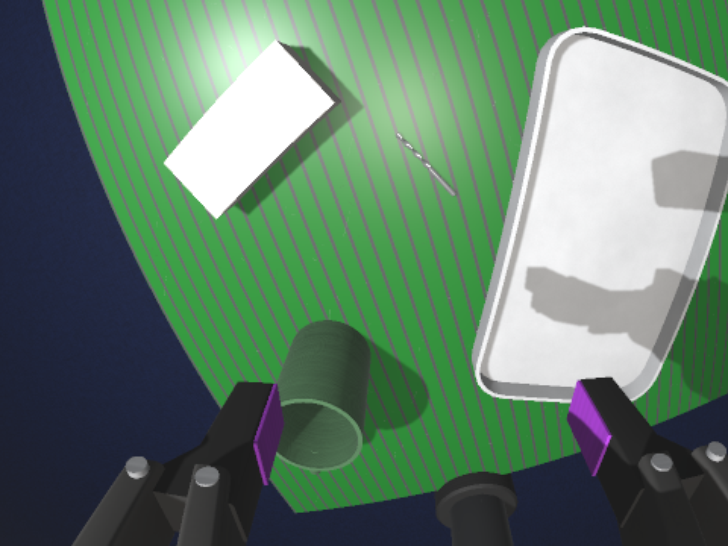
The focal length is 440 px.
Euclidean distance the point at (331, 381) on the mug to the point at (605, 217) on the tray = 23.6 centimetres
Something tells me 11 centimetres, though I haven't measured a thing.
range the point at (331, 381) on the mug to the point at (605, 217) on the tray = 23.6 centimetres
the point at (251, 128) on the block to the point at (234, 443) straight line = 22.7 centimetres
